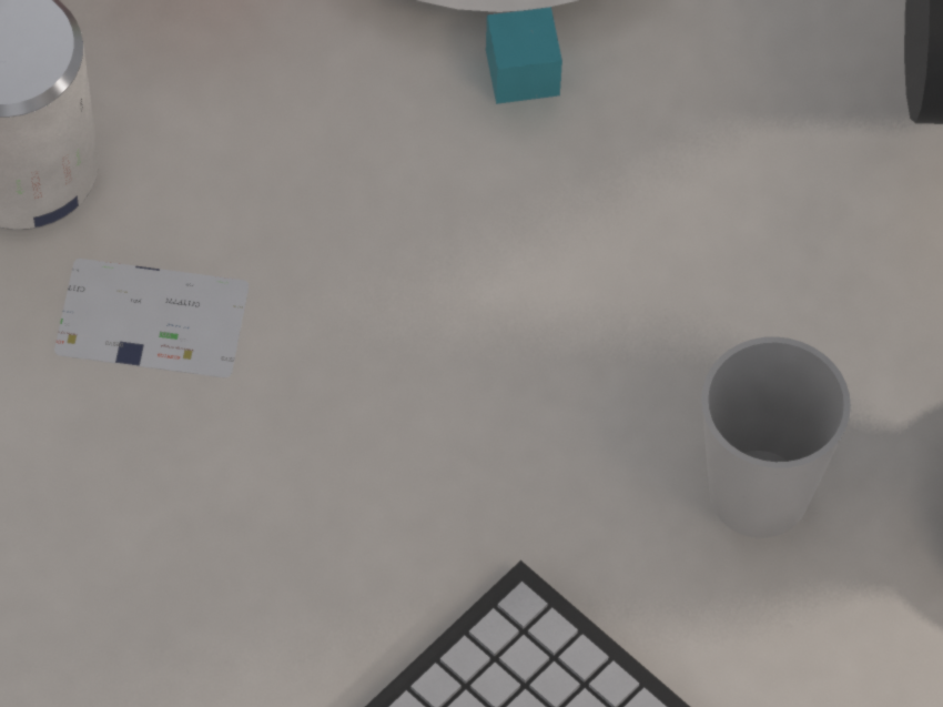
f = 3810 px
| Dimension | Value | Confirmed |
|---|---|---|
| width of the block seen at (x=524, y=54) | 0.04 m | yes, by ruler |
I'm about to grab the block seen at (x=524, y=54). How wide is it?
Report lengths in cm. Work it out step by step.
Physical size = 4.0 cm (as stated)
Answer: 4.0 cm
